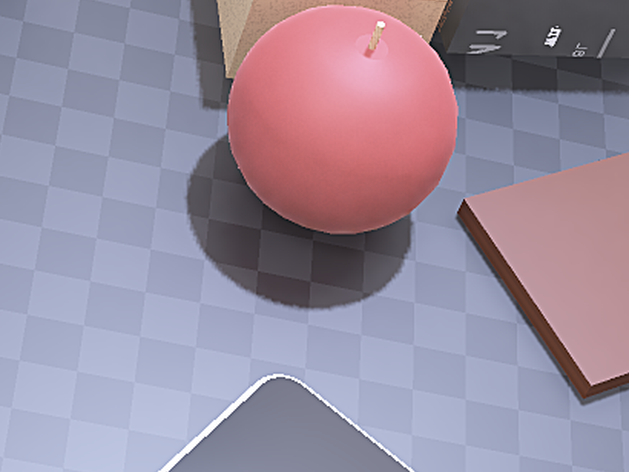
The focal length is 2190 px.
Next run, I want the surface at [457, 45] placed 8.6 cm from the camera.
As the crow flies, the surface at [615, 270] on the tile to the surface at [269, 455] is 14.9 cm.
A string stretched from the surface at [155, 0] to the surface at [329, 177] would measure 12.5 cm.
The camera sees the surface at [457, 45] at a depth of 77.1 cm.
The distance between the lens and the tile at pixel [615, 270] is 71.9 cm.
